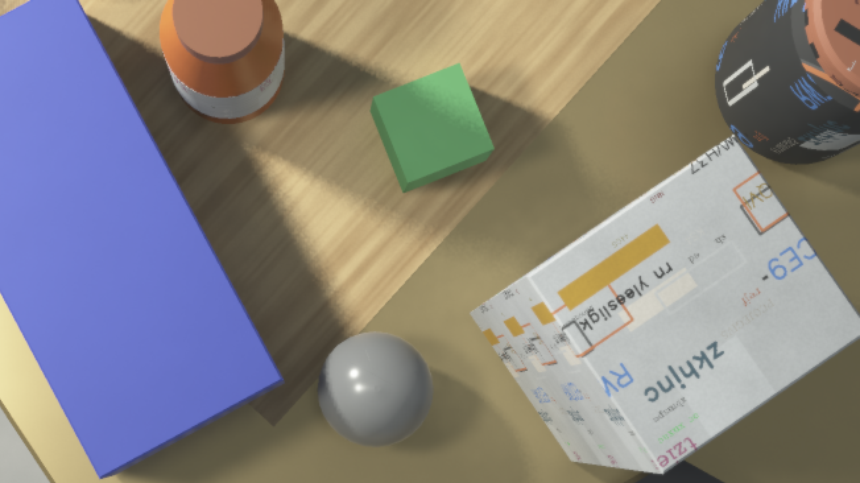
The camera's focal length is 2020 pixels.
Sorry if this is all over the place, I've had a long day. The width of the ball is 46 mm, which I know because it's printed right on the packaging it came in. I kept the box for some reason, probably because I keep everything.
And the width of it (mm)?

46 mm

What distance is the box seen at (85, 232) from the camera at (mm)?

roughly 784 mm

